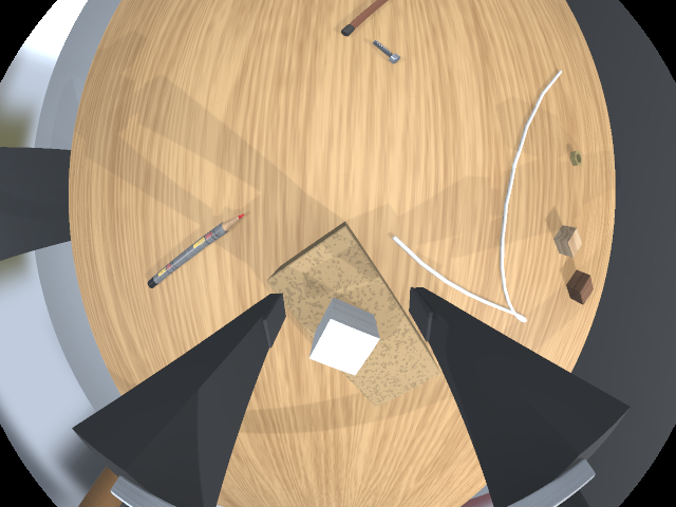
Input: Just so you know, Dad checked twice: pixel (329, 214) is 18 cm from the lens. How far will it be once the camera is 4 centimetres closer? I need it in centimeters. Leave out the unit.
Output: 14
